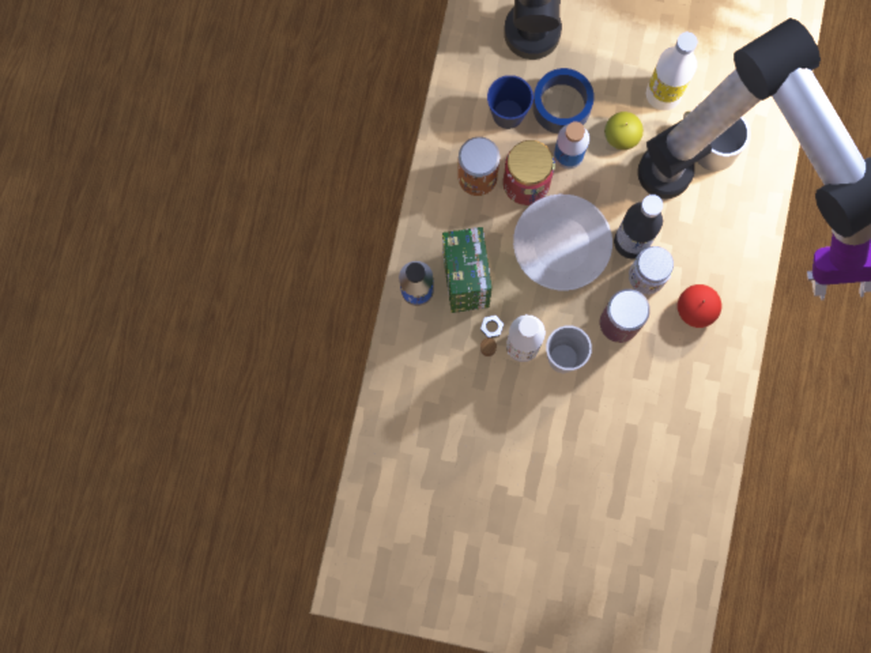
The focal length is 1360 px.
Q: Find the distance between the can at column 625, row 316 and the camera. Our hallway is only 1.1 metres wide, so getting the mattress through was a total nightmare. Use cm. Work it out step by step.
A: Physical size ≈ 6.5 cm
Endpoints: (607, 304), (642, 327)
Apparent size = √((642 - 607)² + (327 - 304)²) = 42 px
Depth = focal length × physical size / apparent size = 1360 × 6.5 / 42 = 210.5 cm
